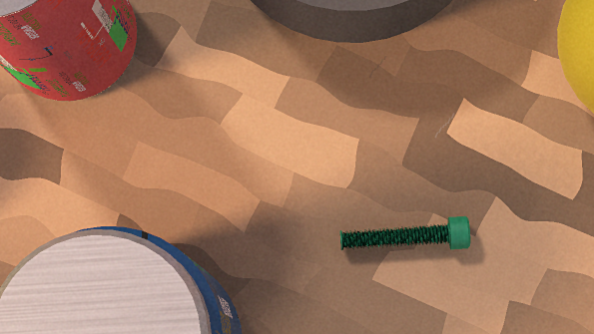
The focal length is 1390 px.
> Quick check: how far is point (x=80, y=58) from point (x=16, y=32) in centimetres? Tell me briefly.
roughly 5cm
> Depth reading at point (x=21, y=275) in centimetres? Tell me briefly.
Its depth is about 42cm.
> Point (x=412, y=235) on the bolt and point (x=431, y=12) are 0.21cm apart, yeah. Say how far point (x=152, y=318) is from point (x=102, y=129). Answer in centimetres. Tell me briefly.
They're about 14cm apart.
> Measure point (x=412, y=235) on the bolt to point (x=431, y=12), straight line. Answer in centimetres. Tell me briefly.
Roughly 9cm. The 0.21cm figure must have the wrong number or unit.
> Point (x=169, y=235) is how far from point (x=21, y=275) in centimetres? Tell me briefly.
Roughly 12cm.
